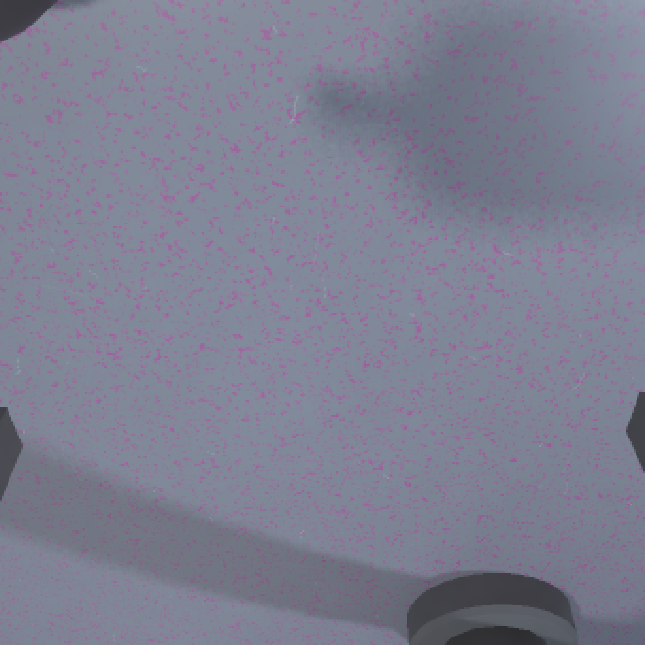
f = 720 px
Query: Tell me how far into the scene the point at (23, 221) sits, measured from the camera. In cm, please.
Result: The point at (23, 221) sits about 24.1 centimetres away.
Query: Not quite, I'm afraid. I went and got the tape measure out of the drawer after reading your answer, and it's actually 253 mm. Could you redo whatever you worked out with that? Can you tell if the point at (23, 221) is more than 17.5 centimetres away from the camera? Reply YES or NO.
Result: YES
